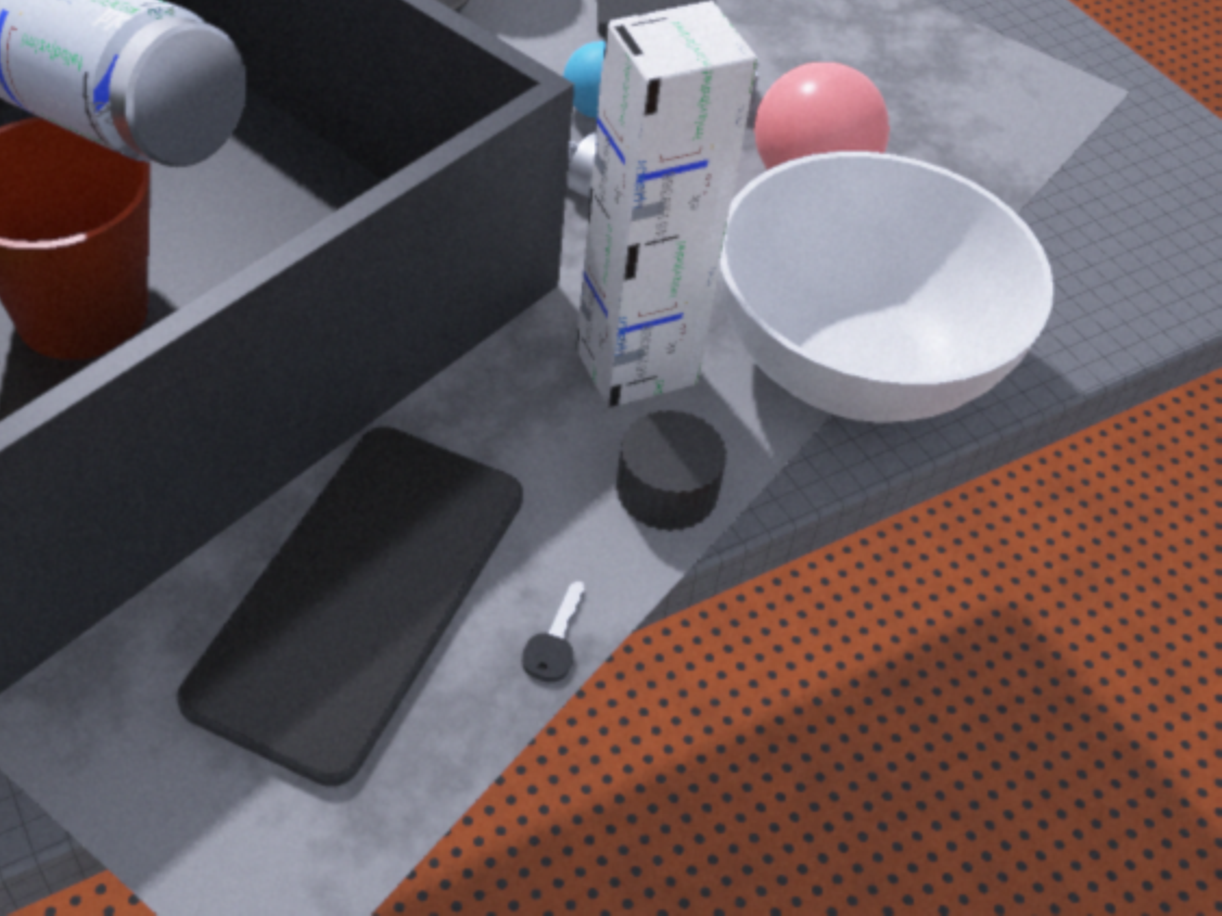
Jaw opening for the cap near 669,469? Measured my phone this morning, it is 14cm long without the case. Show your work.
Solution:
Distance: about 63.5 cm
Opposite edges: (620, 463), (721, 477)
Span in pixels = sqrt((721 - 620)^2 + (477 - 463)^2) = 102 px
Focal length: about 1540 px
Real span = distance * span in pixels / focal length = 63.5 * 102 / 1540 = 4.2 cm
